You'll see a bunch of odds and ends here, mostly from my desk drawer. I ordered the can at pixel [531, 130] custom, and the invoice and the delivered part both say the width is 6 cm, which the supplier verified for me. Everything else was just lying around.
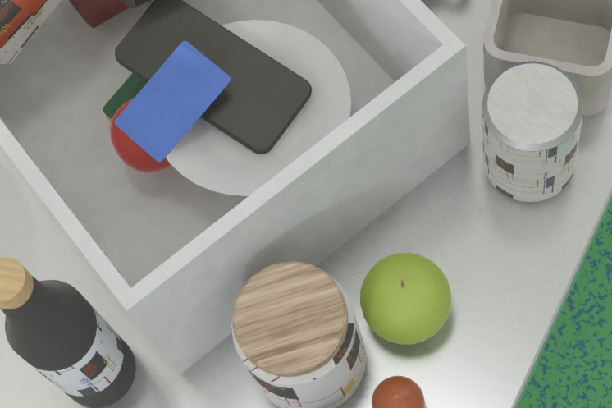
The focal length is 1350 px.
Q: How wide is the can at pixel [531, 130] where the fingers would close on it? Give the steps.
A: Physical size = 6.0 cm (as stated)
Answer: 6.0 cm
